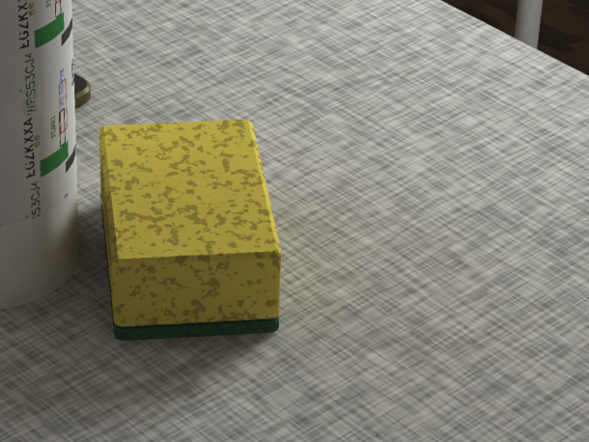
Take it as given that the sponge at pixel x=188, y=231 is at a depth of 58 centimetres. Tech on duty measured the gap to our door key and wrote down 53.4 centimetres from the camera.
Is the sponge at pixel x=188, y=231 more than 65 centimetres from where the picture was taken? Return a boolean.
False

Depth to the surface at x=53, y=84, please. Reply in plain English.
It's 56.4 centimetres away.

